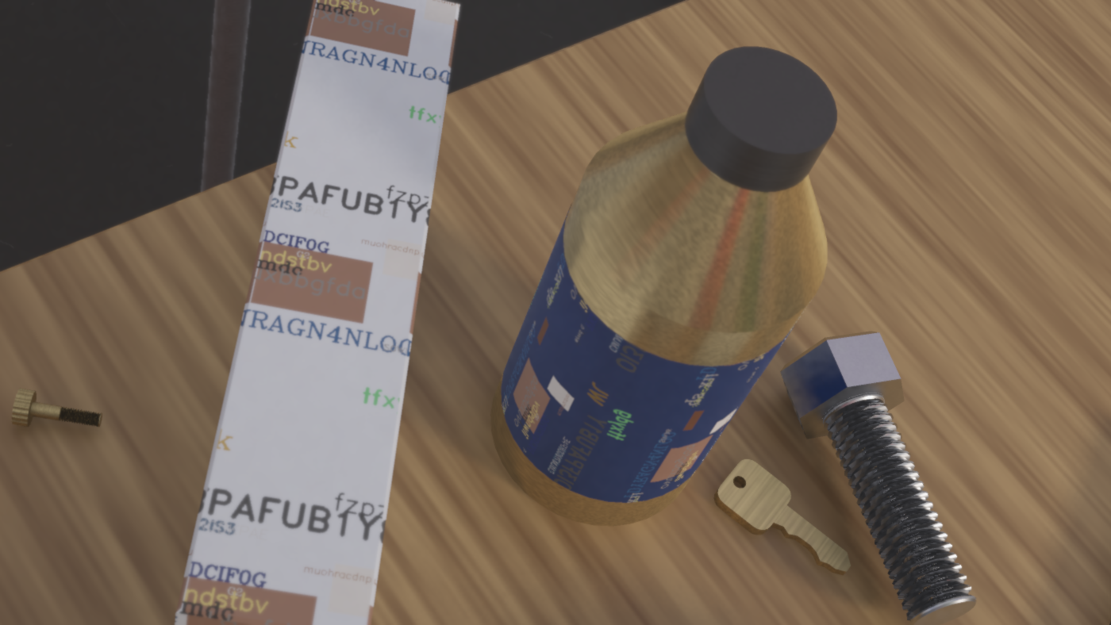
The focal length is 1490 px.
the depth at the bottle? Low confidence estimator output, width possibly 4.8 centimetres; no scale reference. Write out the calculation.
Real span: about 5.9 cm
Edge pixels: (567, 214), (775, 352)
Apparent span = sqrt((775 - 567)^2 + (352 - 214)^2) = 250 px
Distance from the camera = focal length * real span / apparent span = 1490 * 5.9 / 250 = 35.2 cm
